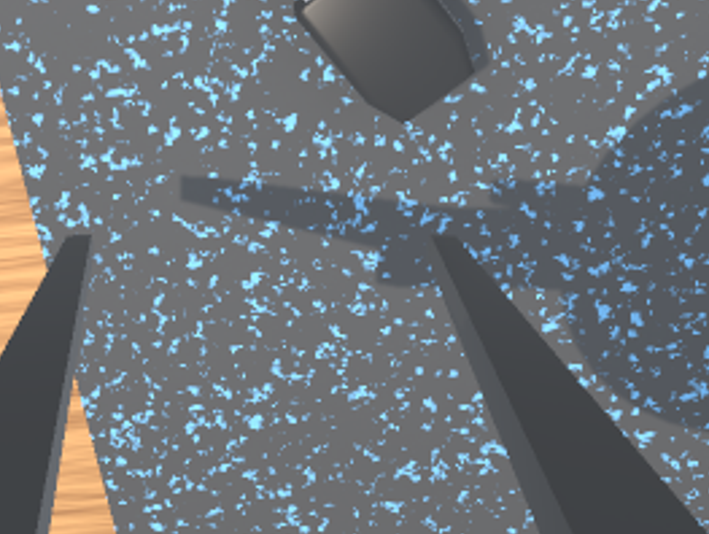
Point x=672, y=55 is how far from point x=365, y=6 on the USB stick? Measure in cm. Roughly 4.8 centimetres.
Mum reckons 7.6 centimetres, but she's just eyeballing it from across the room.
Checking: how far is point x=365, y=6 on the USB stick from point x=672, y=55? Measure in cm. I'd say 4.8 centimetres.
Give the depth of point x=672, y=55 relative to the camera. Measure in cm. Its depth is about 16.7 centimetres.
